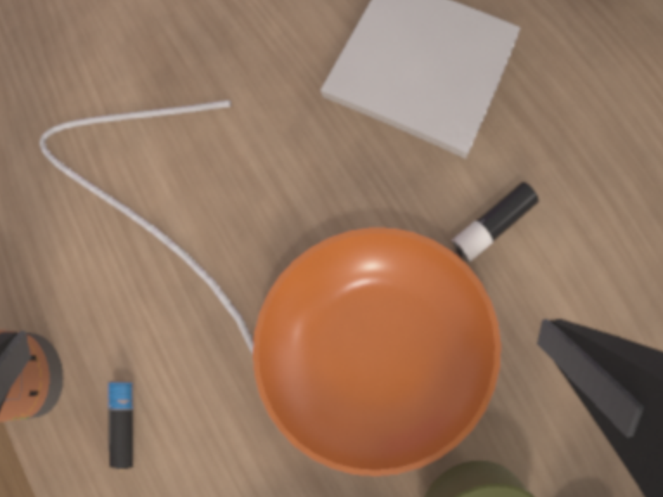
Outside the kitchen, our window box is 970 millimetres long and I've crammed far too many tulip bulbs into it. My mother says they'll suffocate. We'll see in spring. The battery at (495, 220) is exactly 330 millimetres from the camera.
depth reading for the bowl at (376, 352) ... 338 millimetres.
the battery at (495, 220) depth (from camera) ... 330 millimetres.
